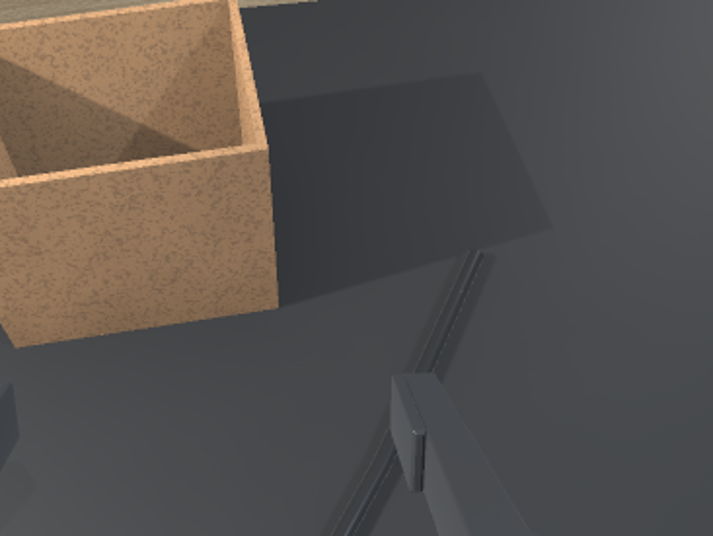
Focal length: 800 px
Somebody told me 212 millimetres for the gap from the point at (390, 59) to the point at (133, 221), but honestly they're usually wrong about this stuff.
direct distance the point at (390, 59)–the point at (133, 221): 186 millimetres
